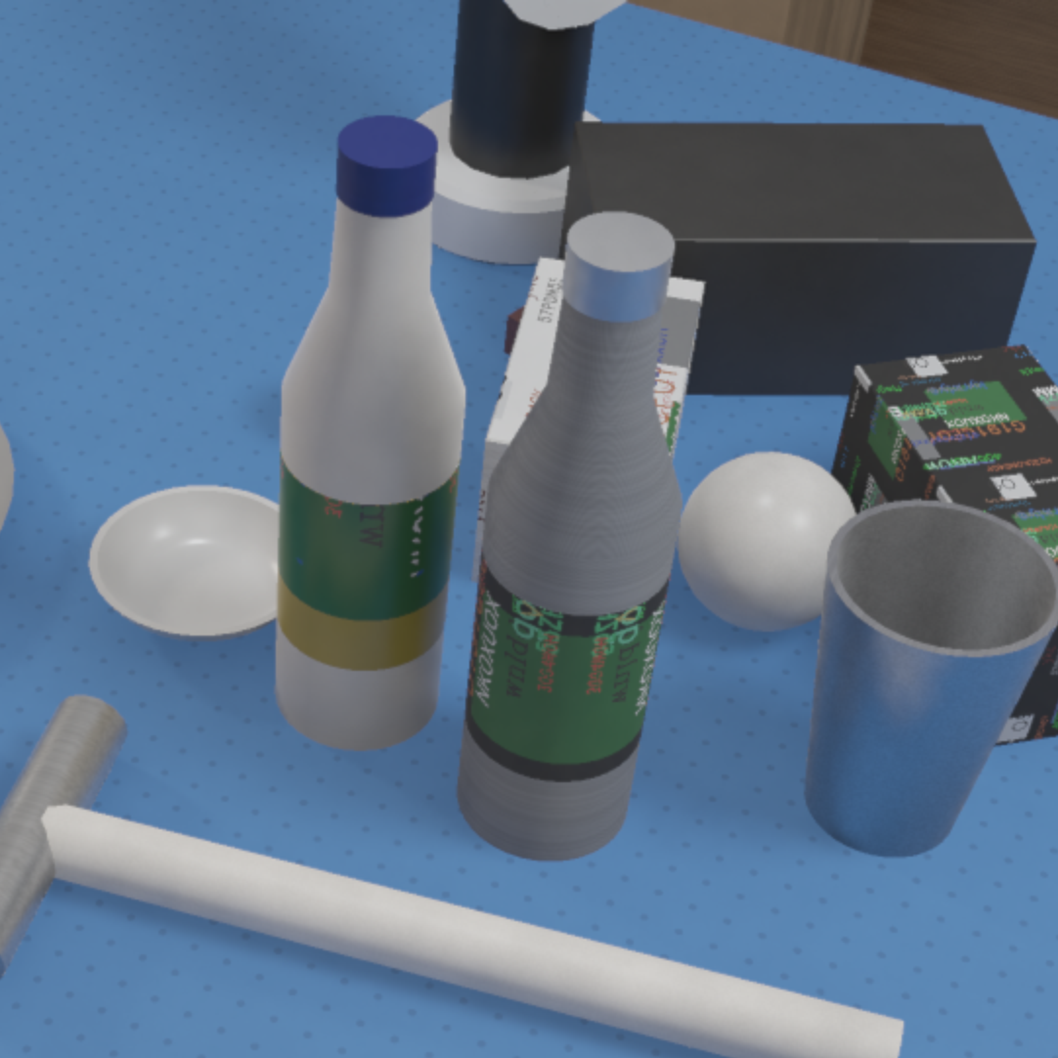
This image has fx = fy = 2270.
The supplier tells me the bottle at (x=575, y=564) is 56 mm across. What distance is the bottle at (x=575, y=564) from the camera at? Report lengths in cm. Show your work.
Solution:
Actual size ≈ 5.6 cm (as stated)
Edges: (486, 520), (673, 552)
Size in the image = √((673 − 486)² + (552 − 520)²) = 190 px
Distance = focal length × actual size / size in the image = 2270 × 5.6 / 190 = 66.9 cm
